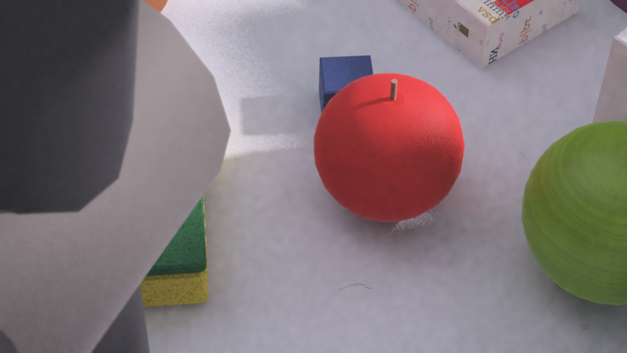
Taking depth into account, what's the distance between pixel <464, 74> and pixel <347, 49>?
2.3 inches
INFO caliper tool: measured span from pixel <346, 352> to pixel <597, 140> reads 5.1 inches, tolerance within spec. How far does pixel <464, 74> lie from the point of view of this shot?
25.4 inches
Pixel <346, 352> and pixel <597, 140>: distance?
5.1 inches
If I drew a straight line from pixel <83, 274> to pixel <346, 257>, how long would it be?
10.3 inches
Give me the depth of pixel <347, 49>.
25.8 inches
